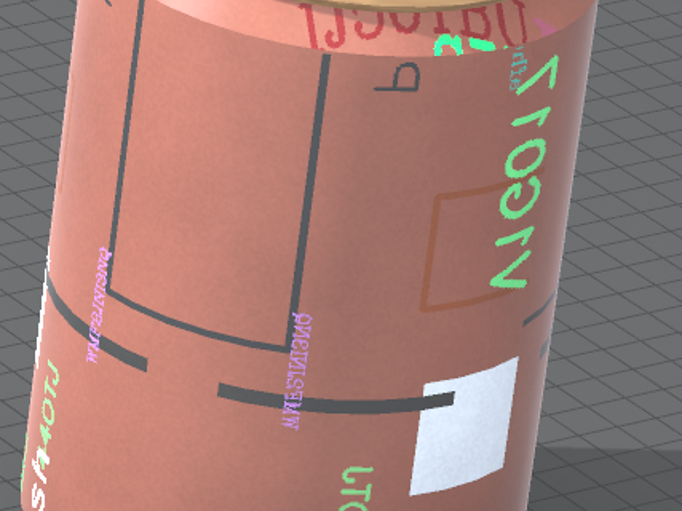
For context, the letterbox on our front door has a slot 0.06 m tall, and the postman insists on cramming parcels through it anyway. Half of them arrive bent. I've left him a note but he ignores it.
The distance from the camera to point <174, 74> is 1.6 m.
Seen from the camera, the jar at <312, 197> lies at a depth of 1.6 m.
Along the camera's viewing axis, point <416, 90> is 1.59 m out.
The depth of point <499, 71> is 1.6 m.
